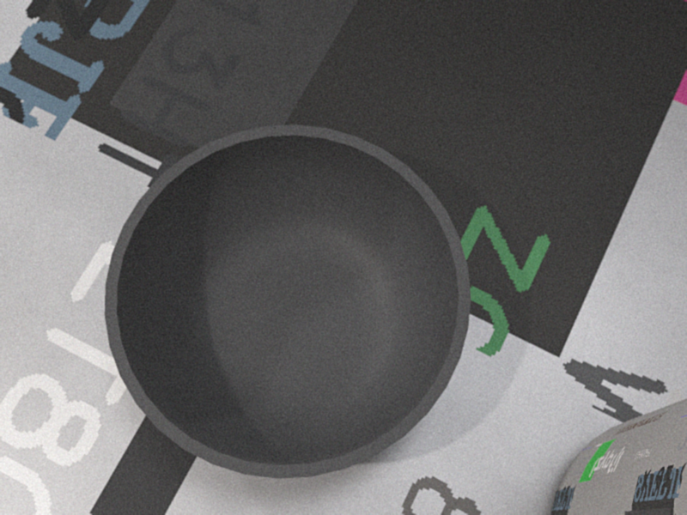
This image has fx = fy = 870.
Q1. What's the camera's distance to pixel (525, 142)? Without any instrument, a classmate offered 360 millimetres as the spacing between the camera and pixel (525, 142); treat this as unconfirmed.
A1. 263 millimetres from the camera.

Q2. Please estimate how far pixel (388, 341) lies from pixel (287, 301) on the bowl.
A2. About 30 millimetres.

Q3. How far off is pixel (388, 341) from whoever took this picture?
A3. Approximately 238 millimetres.

